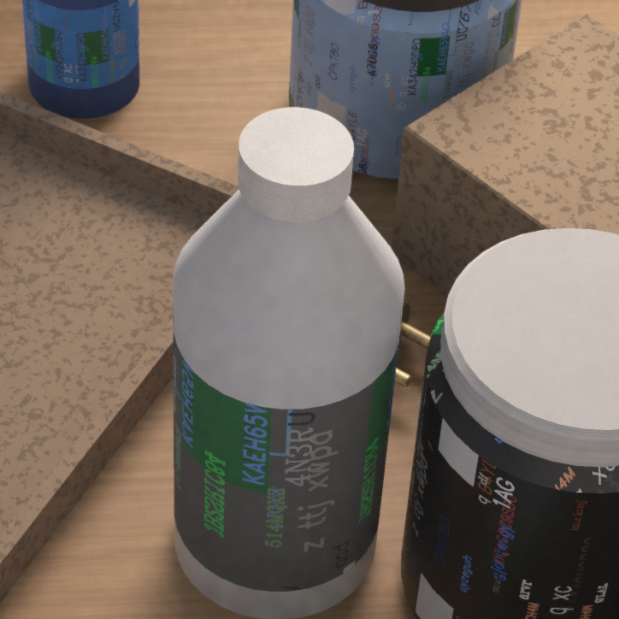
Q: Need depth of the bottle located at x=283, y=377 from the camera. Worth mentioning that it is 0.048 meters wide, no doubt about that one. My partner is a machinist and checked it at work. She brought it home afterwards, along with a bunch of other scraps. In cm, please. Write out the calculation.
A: Real span ≈ 4.8 cm (given)
Edge pixels: (173, 363), (396, 363)
Apparent span = 396 - 173 = 223 px
Focal length ≈ 2110 px
Depth = focal length * real span / apparent span = 2110 * 4.8 / 223 = 45.4 cm
